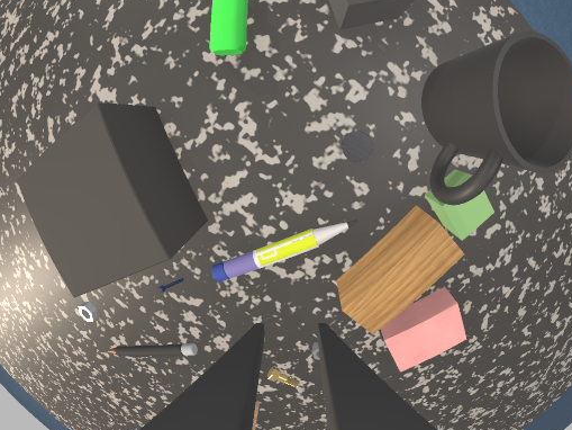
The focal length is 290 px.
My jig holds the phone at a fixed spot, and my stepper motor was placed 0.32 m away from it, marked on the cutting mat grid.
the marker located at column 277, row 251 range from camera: 0.203 m.
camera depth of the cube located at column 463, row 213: 0.167 m.
